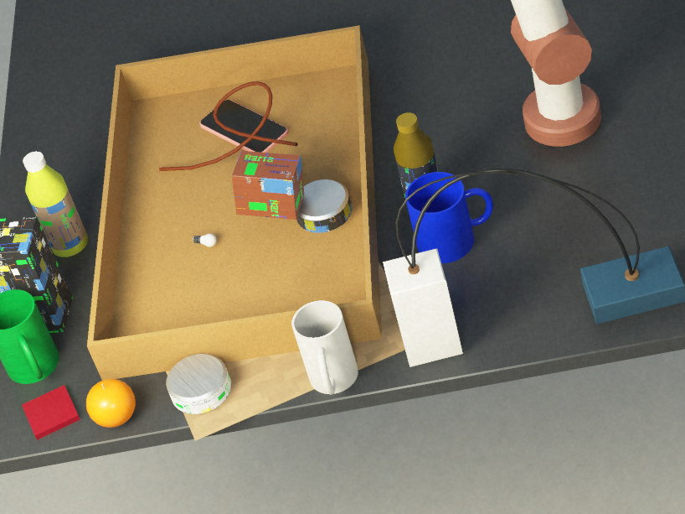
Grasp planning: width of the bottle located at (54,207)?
0.06 metres

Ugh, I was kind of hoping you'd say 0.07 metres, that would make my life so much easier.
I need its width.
0.06 metres

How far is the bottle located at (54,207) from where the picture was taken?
2.71 metres

